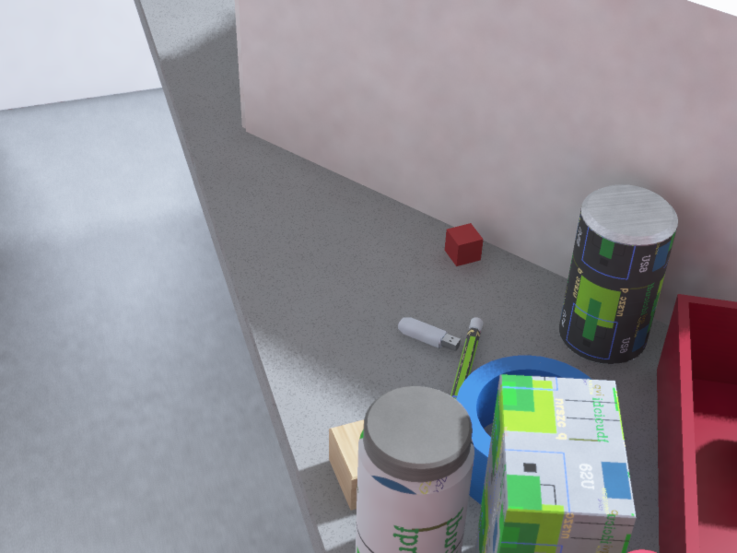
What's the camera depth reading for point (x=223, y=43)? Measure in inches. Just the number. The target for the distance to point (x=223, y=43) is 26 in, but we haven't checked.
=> 46.1
